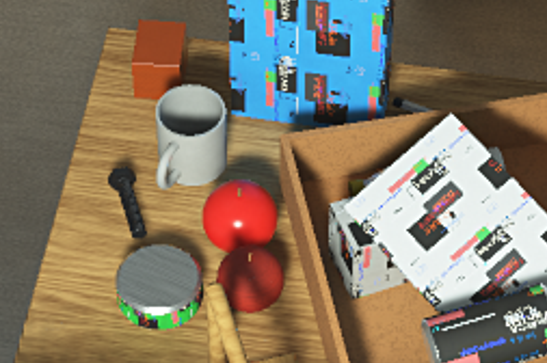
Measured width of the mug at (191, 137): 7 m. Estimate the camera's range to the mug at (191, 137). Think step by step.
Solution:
7 m can't be right, so I'll go by the picture.
Real span ≈ 6.8 cm
Edge pixels: (158, 137), (225, 137)
Apparent span = 225 - 158 = 67 px
Focal length ≈ 2180 px
Depth = focal length × real span / apparent span = 2180 × 6.8 / 67 = 221.3 cm
